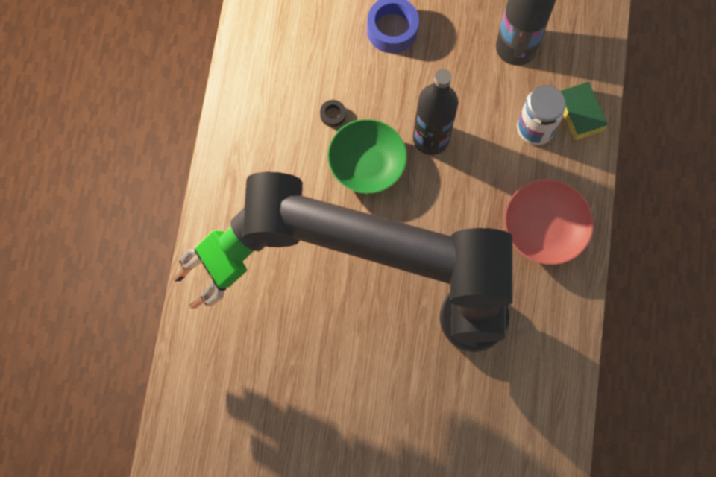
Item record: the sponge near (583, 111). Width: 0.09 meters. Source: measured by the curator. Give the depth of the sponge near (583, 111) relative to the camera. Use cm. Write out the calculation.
Physical size = 9.0 cm (as stated)
Edges: (565, 117), (598, 103)
Size in pixels = √((598 − 565)² + (117 − 103)²) = 36 px
Focal length ≈ 1120 px
Distance from the camera = focal length × physical size / size in pixels = 1120 × 9.0 / 36 = 280.0 cm
